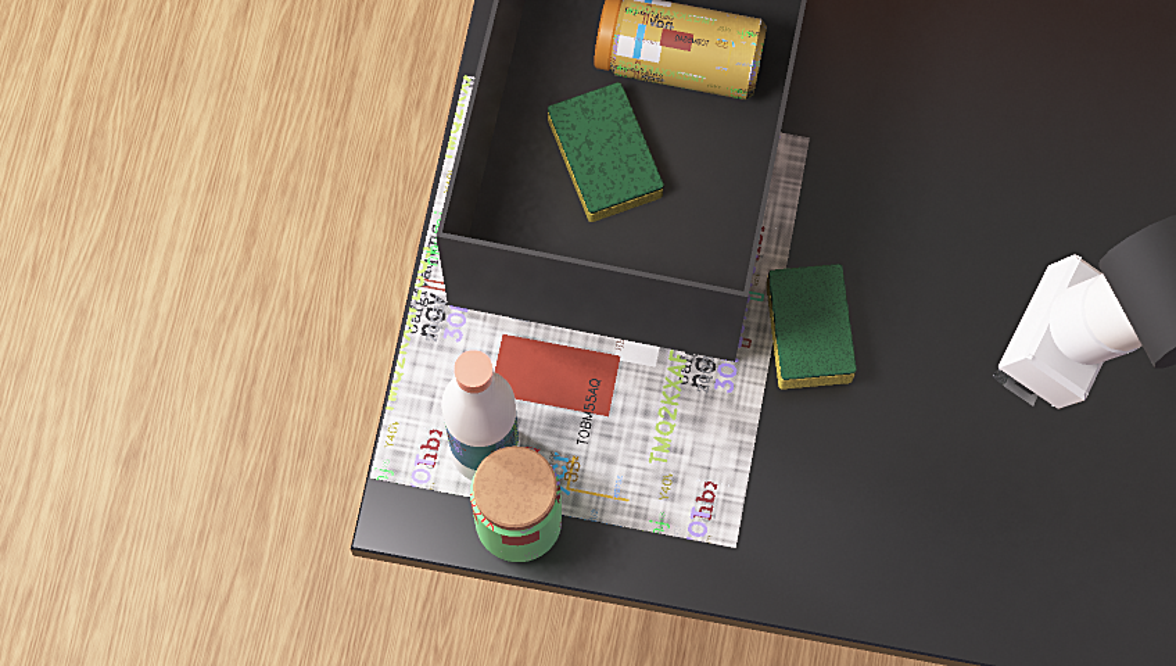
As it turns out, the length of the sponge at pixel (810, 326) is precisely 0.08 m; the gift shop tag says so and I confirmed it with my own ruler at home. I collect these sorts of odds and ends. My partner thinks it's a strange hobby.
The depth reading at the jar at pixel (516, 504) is 1.4 m.
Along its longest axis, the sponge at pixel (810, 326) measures 0.08 m.
